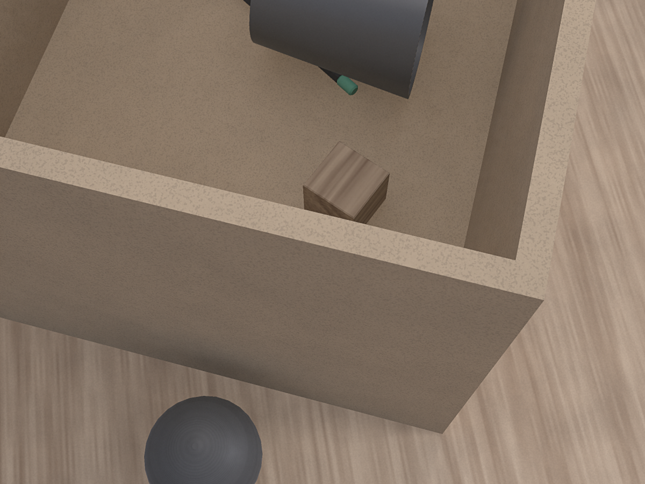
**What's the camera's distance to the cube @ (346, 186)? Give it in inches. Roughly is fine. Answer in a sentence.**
Measured from the camera, the cube @ (346, 186) is 18 inches away.

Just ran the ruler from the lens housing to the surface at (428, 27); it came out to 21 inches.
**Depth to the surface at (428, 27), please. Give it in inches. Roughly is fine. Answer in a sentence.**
The surface at (428, 27) sits 21 inches from the camera.

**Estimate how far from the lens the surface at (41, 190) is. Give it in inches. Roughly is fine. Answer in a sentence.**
The surface at (41, 190) sits 10 inches from the camera.

